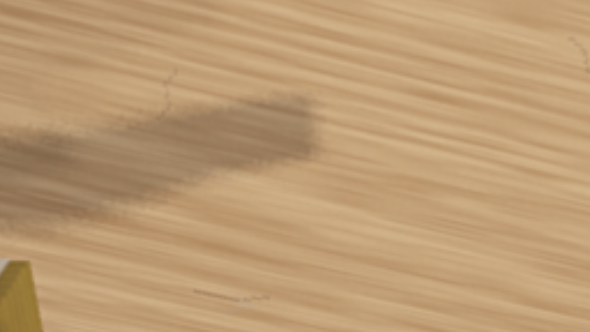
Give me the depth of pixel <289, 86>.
Roughly 17.5 cm.

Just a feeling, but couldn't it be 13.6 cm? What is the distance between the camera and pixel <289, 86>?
I'd estimate 17.5 cm.

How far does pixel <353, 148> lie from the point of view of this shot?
Somewhere near 18 cm.

